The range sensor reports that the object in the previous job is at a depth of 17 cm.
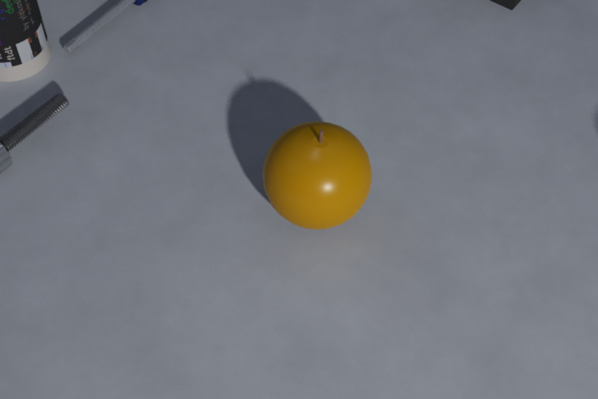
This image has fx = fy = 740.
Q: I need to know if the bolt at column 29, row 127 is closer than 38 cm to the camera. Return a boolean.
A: false
